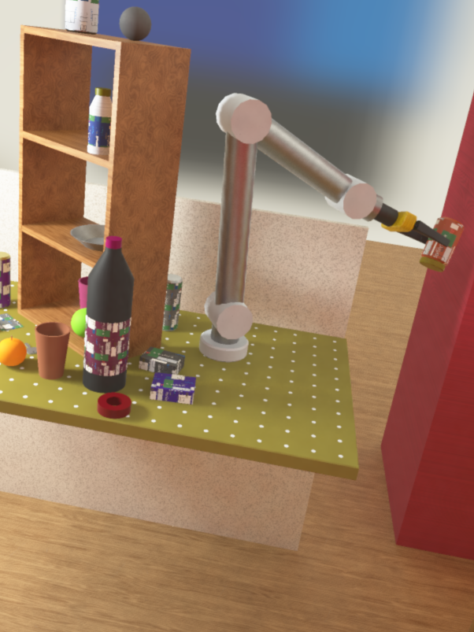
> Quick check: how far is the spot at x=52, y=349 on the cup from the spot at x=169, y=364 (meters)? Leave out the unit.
0.25
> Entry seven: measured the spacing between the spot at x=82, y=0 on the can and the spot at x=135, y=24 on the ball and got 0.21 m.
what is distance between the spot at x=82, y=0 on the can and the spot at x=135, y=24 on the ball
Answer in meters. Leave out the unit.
0.21
